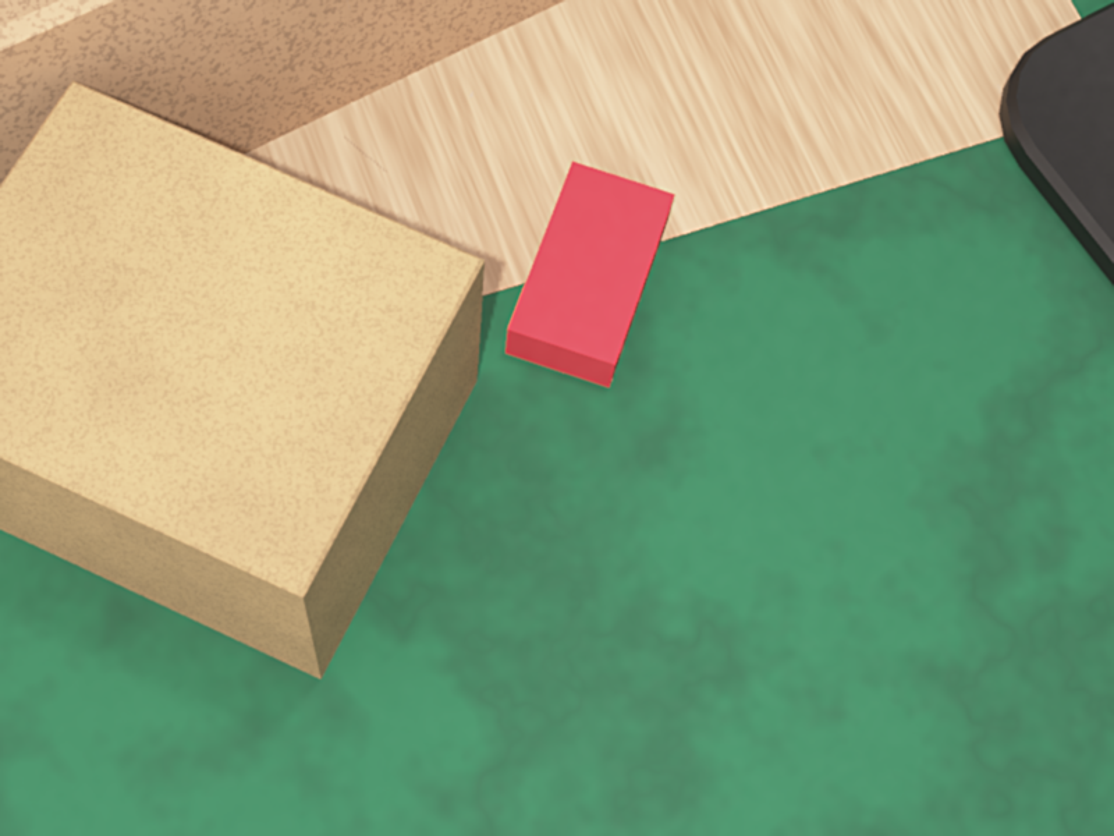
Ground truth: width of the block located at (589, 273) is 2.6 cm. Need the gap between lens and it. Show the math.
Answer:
Physical size ≈ 2.6 cm (your figure)
Opposite edges: (536, 255), (642, 291)
Size in the image = sqrt((642 - 536)^2 + (291 - 255)^2) = 112 px
Focal length ≈ 1720 px
Depth = focal length * physical size / size in the image = 1720 * 2.6 / 112 = 39.9 cm
